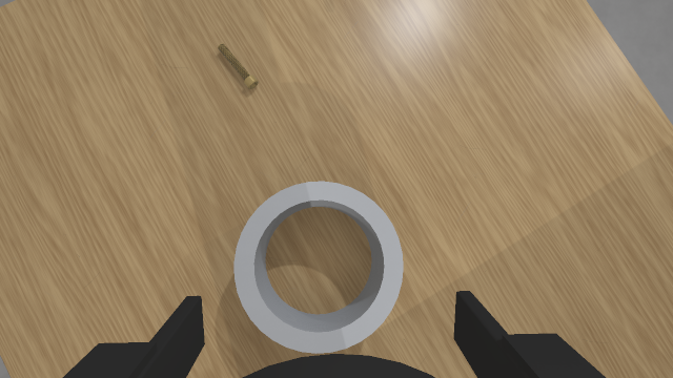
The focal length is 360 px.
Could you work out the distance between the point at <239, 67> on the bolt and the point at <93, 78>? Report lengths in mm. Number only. 108
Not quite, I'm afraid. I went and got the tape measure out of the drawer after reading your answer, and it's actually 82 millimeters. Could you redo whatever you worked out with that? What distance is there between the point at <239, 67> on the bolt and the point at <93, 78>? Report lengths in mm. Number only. 82
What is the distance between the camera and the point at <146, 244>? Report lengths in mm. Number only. 191
